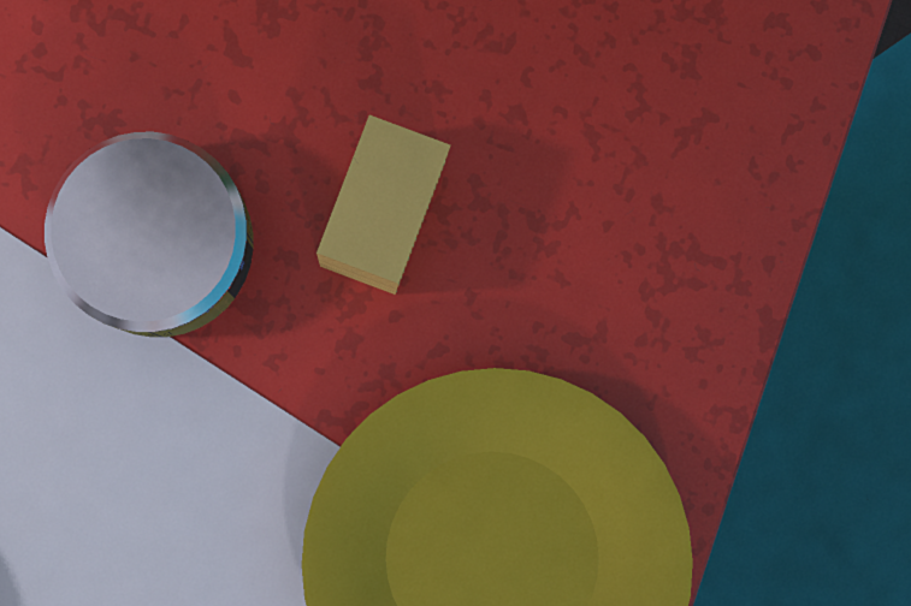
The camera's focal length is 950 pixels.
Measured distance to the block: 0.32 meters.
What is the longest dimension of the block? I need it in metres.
approx. 0.053 meters

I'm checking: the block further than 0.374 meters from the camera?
no

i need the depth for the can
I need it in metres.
approx. 0.319 meters

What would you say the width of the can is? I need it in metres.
approx. 0.067 meters

